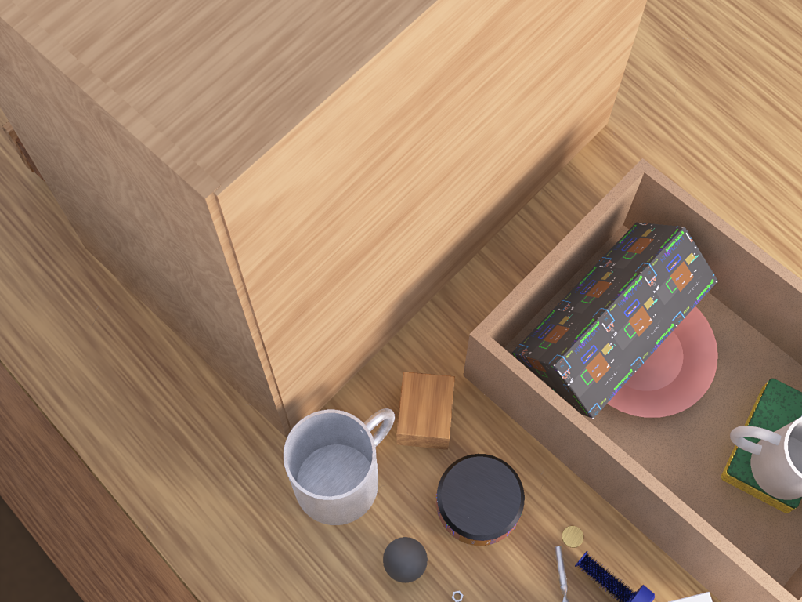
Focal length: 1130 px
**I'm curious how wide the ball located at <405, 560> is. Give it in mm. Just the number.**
41

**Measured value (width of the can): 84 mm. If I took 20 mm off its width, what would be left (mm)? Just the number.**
64

